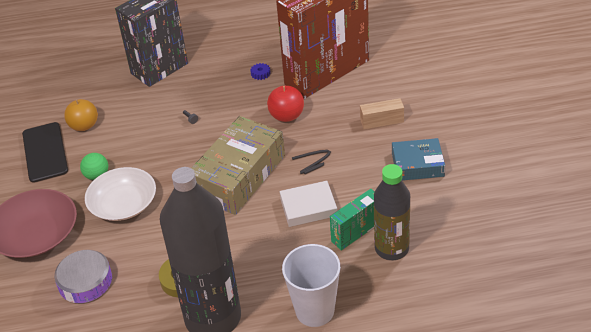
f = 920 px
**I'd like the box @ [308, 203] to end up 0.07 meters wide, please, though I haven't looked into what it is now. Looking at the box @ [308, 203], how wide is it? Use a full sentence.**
The box @ [308, 203] measures 0.09 meters across.

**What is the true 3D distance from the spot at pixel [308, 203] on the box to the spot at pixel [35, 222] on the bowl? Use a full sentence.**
From the spot at pixel [308, 203] on the box to the spot at pixel [35, 222] on the bowl it is 0.47 meters.

